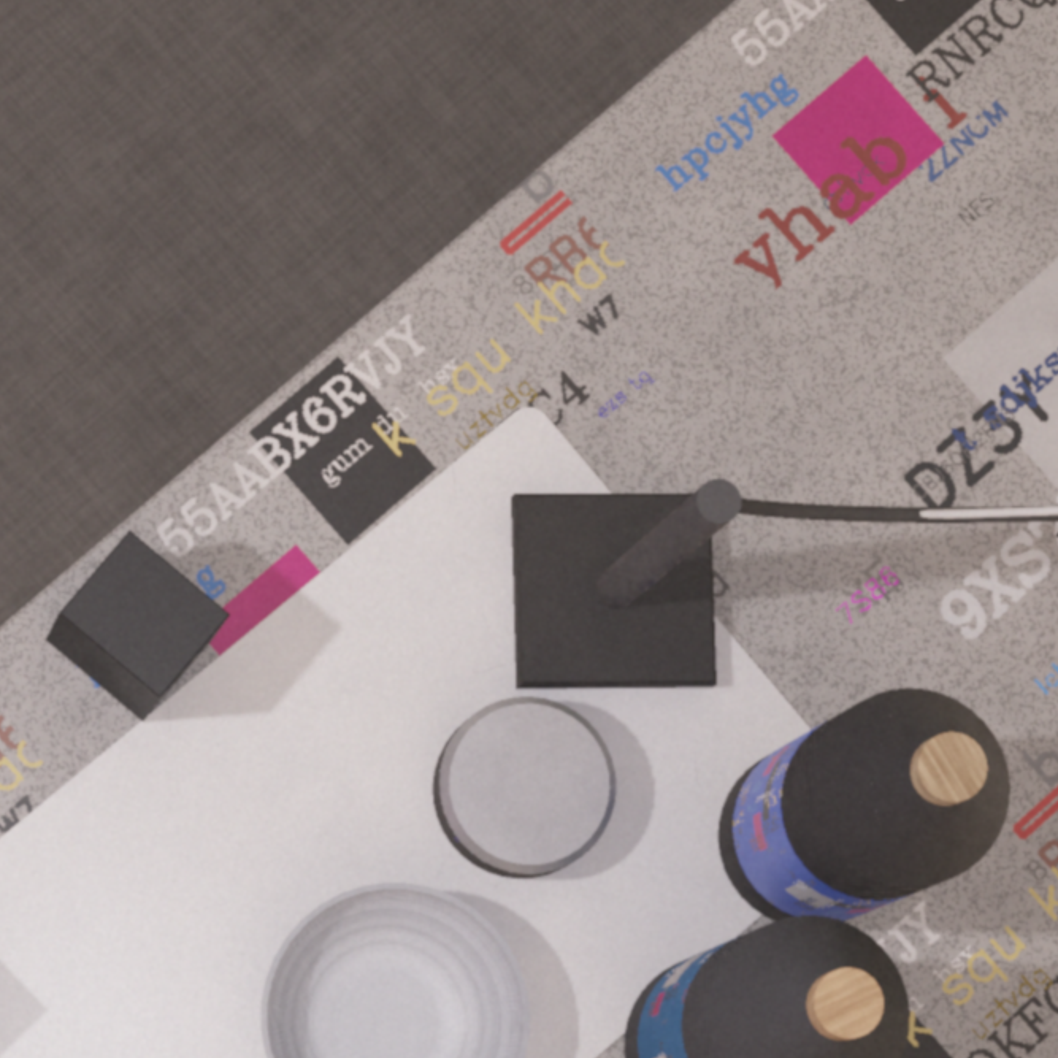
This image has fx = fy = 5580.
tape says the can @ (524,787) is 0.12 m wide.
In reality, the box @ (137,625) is 0.08 m wide.
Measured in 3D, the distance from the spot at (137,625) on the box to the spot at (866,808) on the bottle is 0.49 m.
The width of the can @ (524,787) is 0.12 m.
